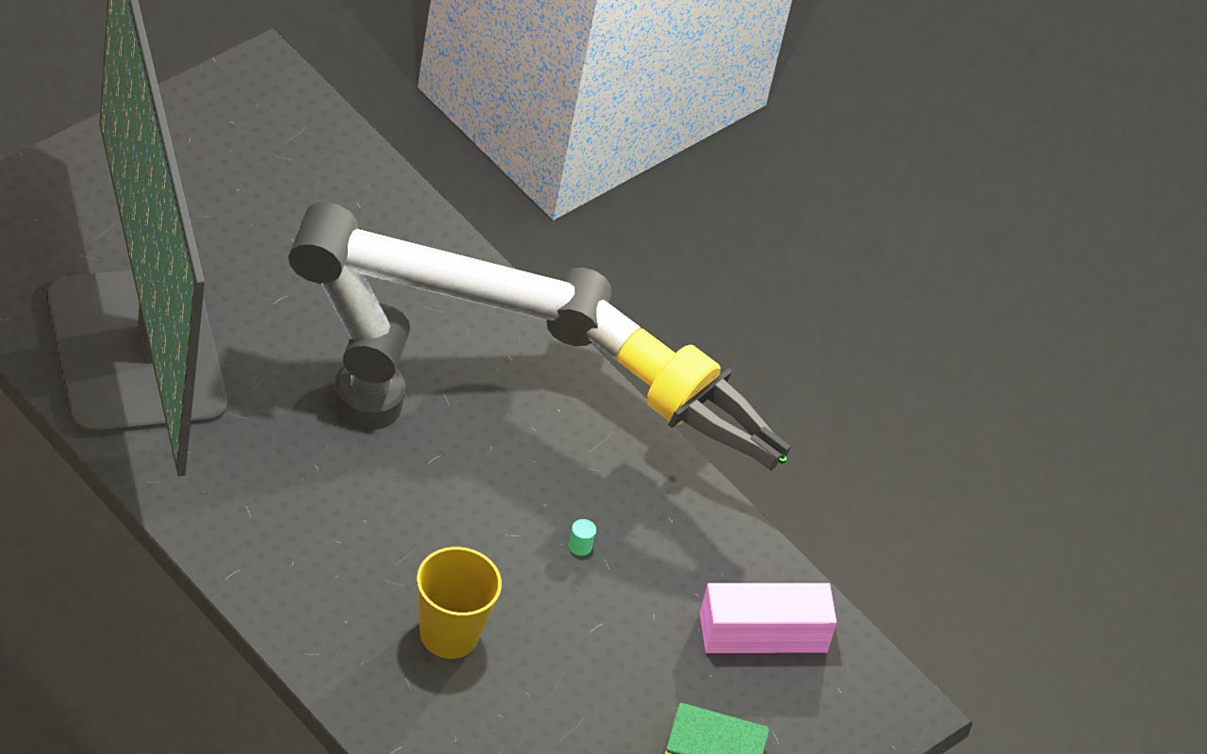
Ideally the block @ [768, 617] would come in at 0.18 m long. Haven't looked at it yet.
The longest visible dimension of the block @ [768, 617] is 0.14 m.
